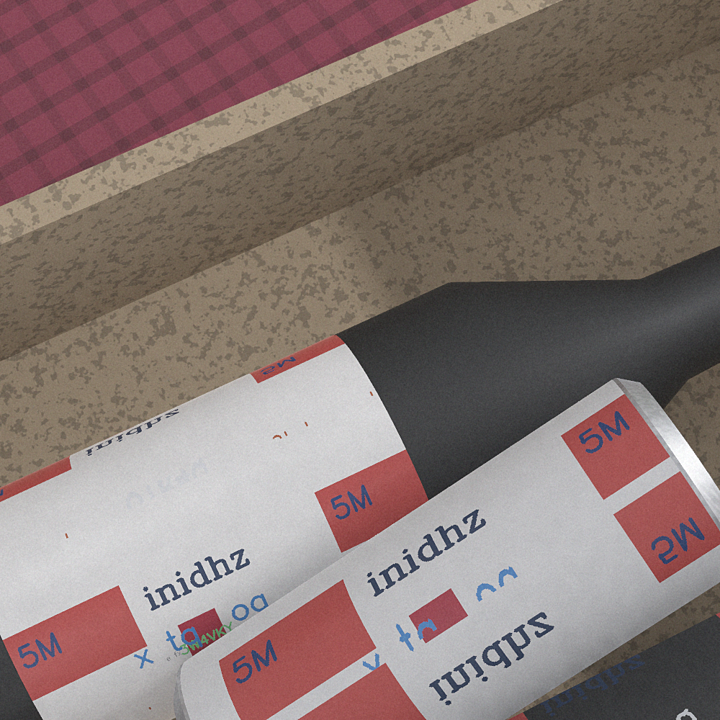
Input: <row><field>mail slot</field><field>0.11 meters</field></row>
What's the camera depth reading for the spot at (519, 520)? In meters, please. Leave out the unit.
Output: 0.332
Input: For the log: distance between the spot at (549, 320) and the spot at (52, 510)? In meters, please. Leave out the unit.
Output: 0.139
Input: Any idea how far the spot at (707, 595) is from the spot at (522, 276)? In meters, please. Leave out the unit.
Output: 0.114
